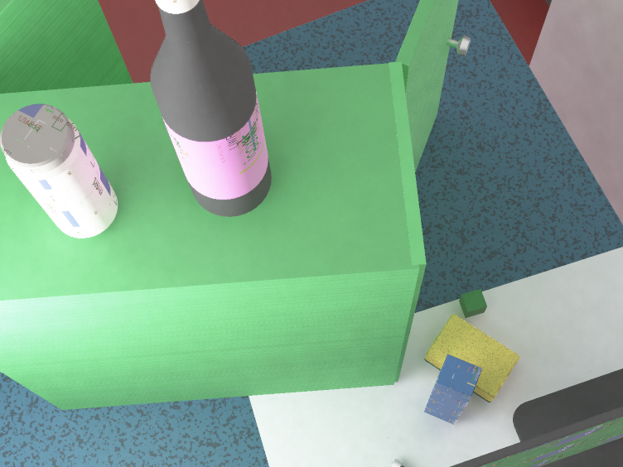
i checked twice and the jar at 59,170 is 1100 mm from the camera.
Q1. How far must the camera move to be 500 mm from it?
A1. 600 mm.

